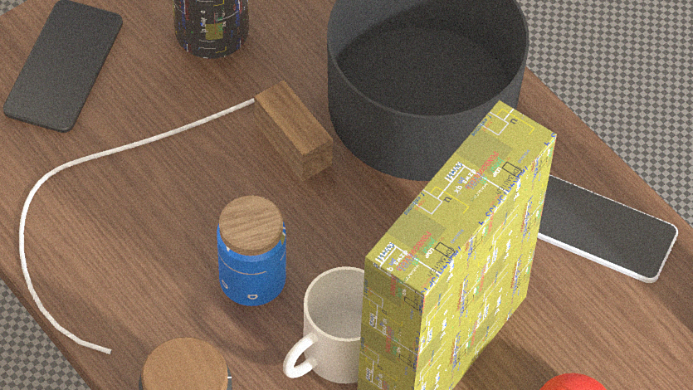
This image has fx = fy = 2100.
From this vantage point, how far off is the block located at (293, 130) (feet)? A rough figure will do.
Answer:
7 ft
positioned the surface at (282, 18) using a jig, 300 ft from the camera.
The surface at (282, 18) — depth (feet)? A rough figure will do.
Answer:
That 300 ft doesn't fit this picture. I'd estimate 7 ft.
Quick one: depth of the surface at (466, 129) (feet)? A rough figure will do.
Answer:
7 ft
